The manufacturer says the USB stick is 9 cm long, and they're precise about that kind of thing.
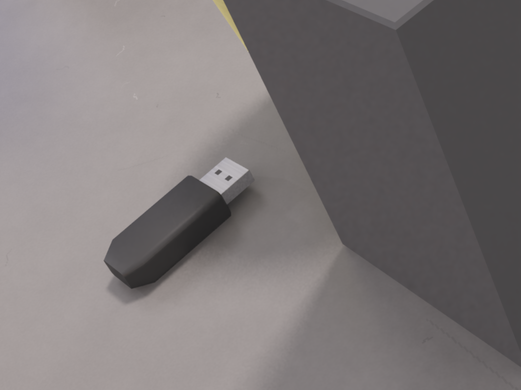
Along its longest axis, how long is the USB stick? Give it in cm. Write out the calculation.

True span = 9.0 cm, as given
There's nothing to calculate: the length is 9.0 cm.
